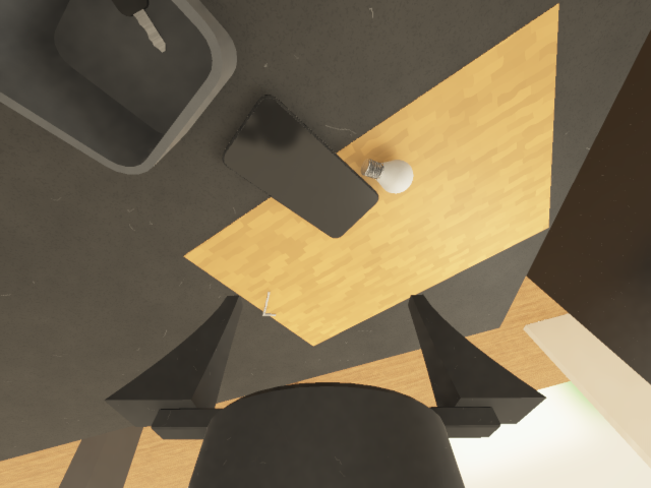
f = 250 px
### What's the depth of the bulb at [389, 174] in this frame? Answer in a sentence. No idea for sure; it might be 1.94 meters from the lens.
I'd say 0.242 meters.

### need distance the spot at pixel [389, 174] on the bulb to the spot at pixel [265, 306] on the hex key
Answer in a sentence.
That's roughly 0.251 meters.

